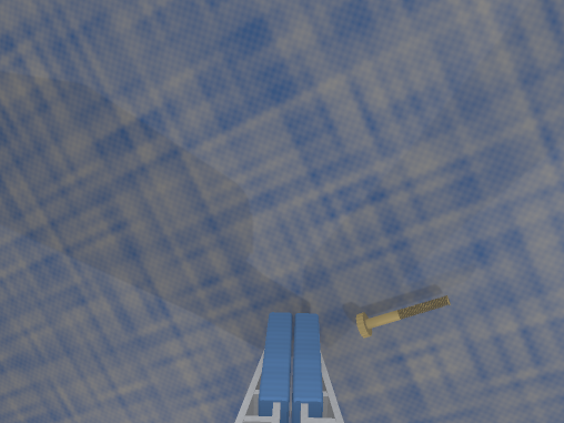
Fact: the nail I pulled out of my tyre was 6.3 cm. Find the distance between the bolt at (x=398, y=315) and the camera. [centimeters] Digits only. 13.9
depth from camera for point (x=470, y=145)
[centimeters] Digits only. 12.6
